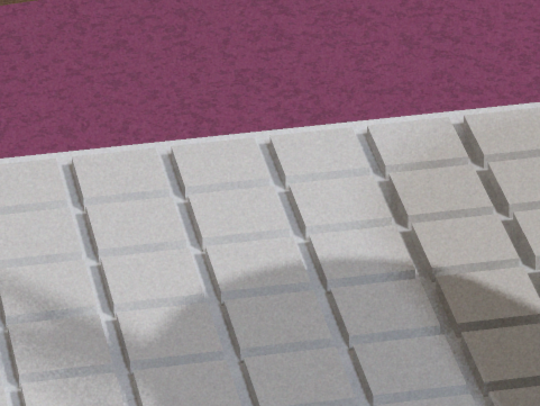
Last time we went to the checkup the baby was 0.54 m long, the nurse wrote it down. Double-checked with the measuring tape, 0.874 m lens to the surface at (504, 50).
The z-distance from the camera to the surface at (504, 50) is 0.874 m.
